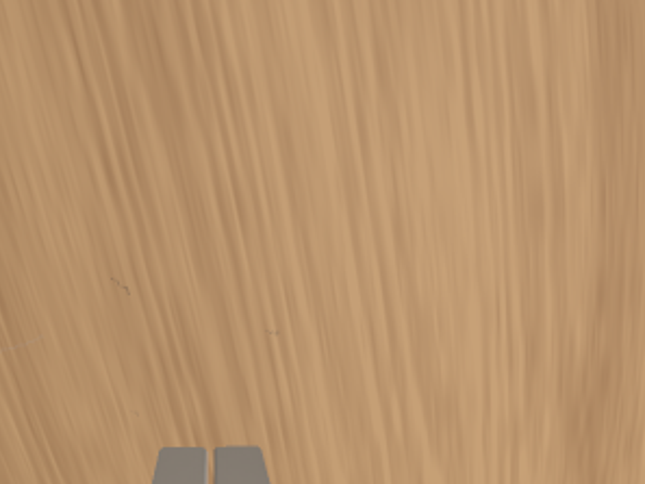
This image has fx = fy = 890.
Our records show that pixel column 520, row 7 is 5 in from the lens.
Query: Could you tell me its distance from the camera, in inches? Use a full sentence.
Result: The depth of pixel column 520, row 7 is 5 in.
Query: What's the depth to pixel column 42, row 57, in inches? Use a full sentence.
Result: The range from the camera to pixel column 42, row 57 is 4.9 in.
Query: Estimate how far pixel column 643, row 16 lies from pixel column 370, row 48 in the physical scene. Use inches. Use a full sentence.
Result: From pixel column 370, row 48 to pixel column 643, row 16 it is 1.7 in.
